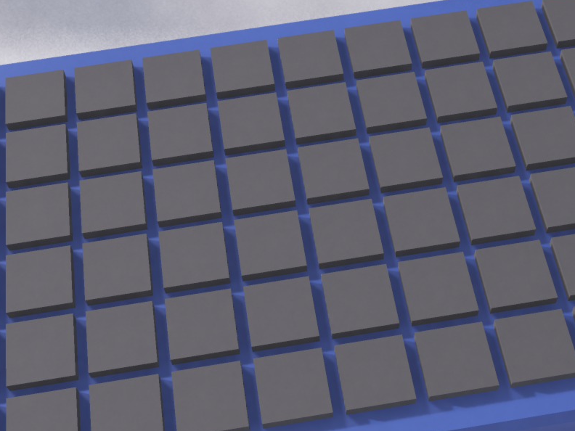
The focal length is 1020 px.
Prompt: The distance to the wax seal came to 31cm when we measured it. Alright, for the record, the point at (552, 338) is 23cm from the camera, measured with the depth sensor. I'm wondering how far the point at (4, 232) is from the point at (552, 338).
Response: 14cm

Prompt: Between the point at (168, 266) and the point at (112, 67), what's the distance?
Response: 7cm

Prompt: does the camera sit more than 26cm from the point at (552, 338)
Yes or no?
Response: no

